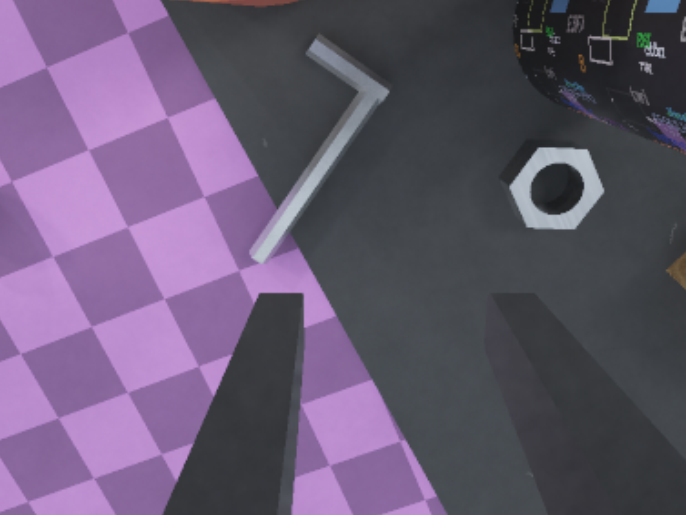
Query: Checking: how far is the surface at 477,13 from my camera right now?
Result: ~207 millimetres
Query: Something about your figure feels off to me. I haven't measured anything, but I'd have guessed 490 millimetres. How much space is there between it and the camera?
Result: ~207 millimetres
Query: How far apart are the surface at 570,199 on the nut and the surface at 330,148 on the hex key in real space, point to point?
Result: ~78 millimetres
